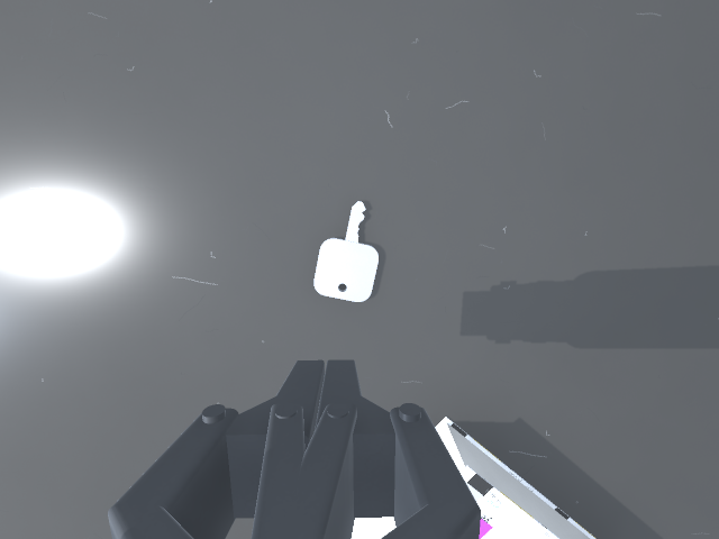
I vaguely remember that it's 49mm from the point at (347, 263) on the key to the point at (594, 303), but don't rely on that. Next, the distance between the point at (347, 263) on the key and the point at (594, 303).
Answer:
120mm.
